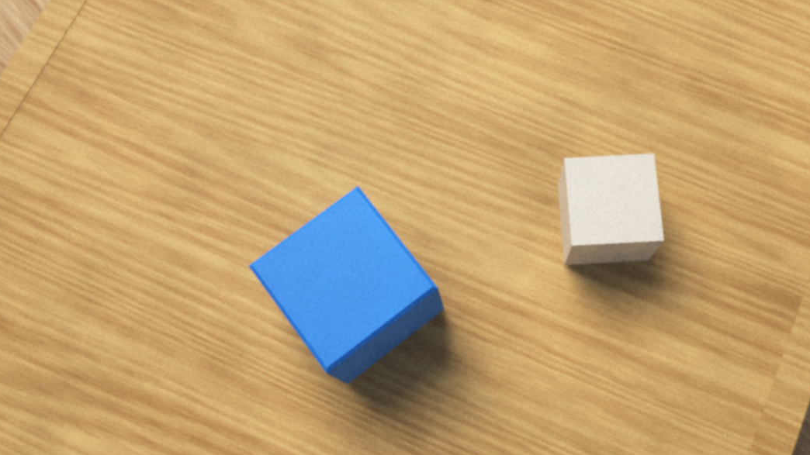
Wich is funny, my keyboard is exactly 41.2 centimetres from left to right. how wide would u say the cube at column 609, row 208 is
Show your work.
Distance from the camera ≈ 29.6 cm
Edges: (560, 211), (660, 206)
Size in pixels = √((660 - 560)² + (211 - 206)²) = 100 px
Focal length ≈ 880 px
Physical size = distance from the camera · size in pixels / focal length = 29.6 · 100 / 880 = 3.4 cm
